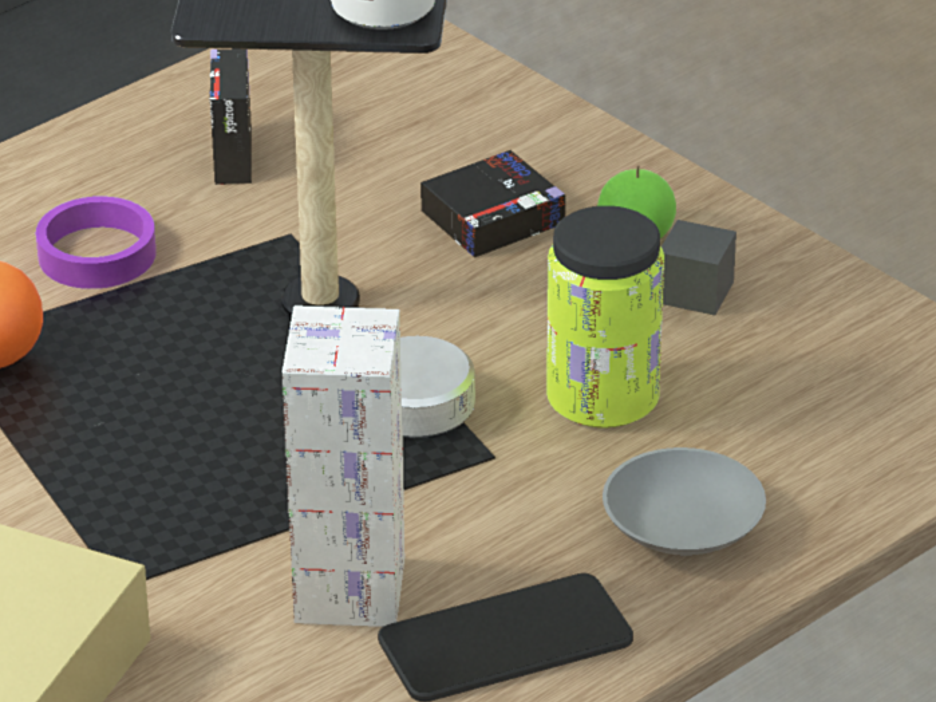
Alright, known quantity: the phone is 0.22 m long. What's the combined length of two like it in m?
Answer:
0.44 m
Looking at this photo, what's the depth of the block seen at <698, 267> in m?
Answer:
3.57 m
